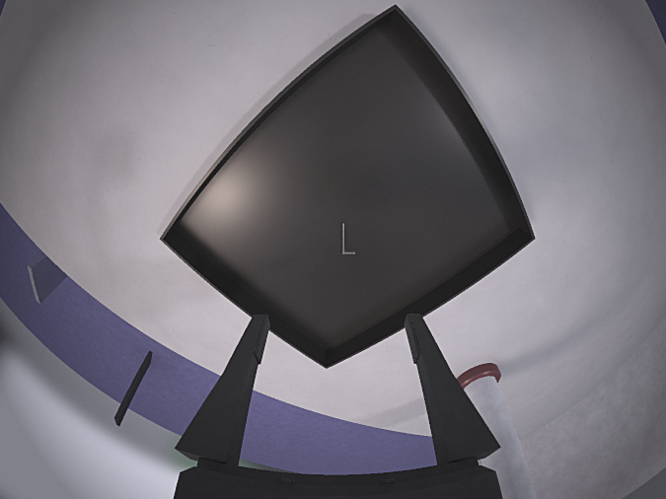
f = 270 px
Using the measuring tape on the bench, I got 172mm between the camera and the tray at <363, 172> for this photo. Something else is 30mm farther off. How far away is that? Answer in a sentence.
That comes to 202mm.

